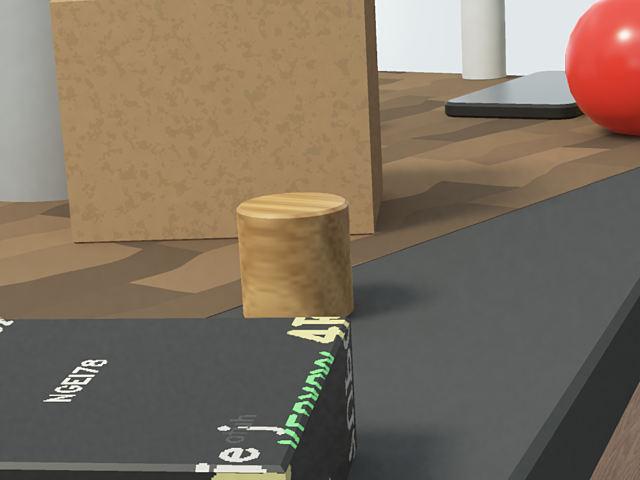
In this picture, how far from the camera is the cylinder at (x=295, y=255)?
13.1 inches
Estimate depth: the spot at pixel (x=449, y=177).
21 inches
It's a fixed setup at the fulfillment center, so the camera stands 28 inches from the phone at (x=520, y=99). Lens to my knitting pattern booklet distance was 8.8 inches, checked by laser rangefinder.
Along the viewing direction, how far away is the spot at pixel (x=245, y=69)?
17.2 inches
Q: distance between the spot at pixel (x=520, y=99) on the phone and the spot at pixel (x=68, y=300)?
15.3 inches
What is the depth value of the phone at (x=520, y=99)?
28 inches
